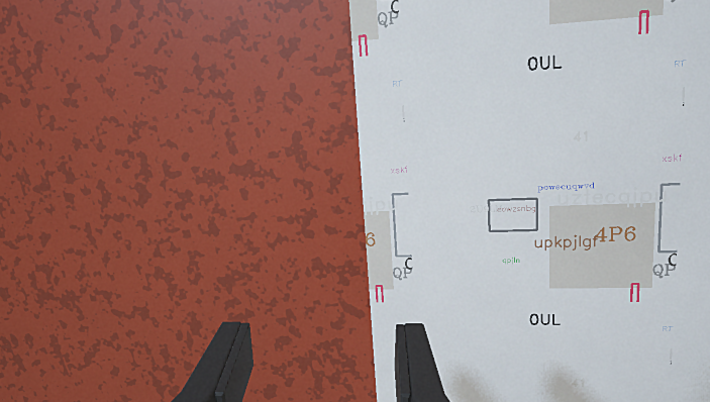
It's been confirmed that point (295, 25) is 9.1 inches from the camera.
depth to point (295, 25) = 9.1 inches
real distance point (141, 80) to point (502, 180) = 6.9 inches
